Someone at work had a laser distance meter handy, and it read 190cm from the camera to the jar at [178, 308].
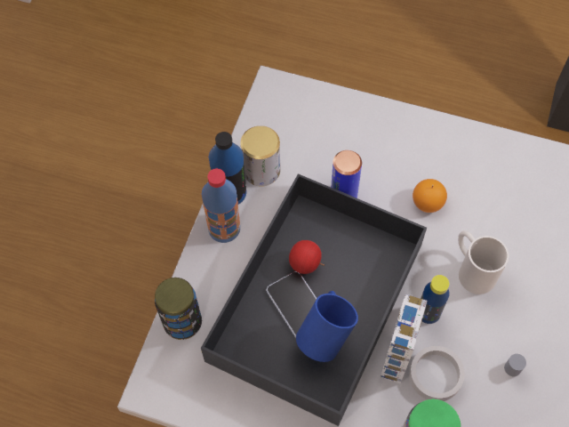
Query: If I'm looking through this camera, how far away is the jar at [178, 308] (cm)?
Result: 190 centimetres
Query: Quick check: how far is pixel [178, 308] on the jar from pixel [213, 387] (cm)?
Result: 23 centimetres
